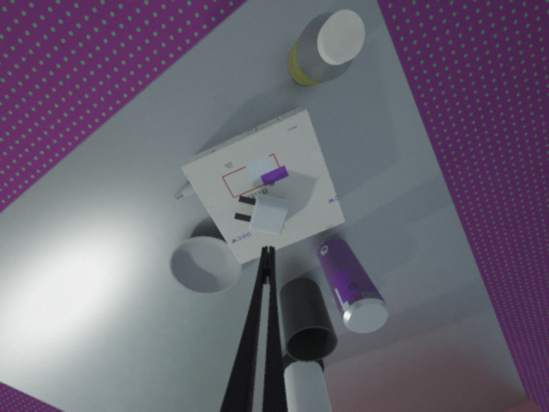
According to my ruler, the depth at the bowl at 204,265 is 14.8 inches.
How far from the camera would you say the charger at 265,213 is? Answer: 10.2 inches.
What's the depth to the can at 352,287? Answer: 10.9 inches.
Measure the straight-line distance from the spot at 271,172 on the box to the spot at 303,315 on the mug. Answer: 8.3 inches.
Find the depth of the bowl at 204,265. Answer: 14.8 inches.
